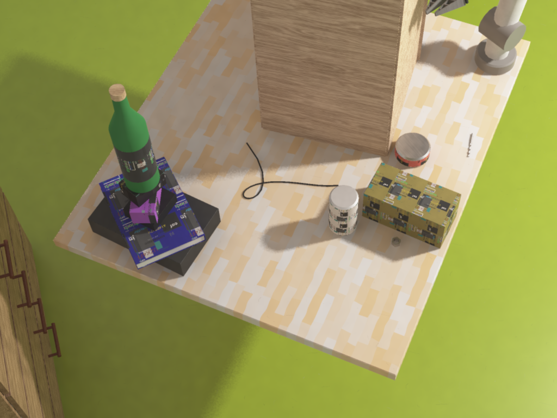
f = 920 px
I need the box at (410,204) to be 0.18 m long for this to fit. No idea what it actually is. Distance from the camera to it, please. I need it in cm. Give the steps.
Physical size ≈ 20.6 cm
Edges: (367, 186), (452, 222)
Size in the image = √((452 − 367)² + (222 − 186)²) = 92 px
Depth = focal length × physical size ÷ size in the image = 920 × 20.6 ÷ 92 = 206.0 cm
